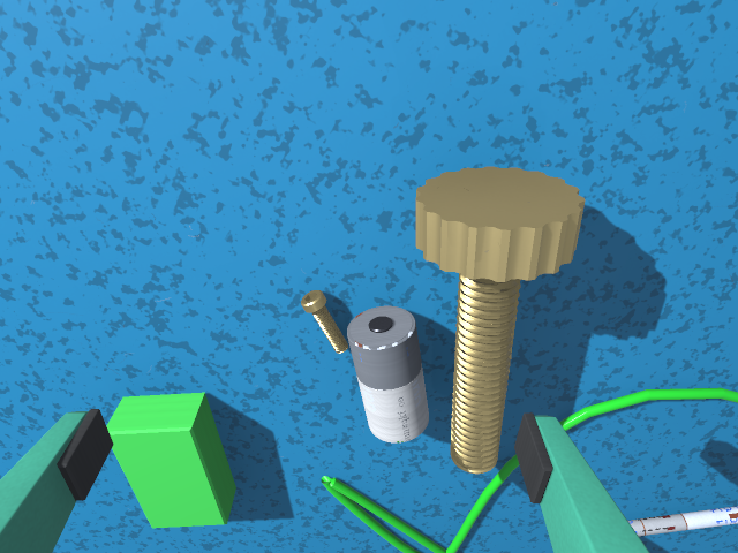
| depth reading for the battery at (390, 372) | 7 inches |
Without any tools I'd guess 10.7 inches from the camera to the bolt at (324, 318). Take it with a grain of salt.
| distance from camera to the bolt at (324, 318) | 7.5 inches |
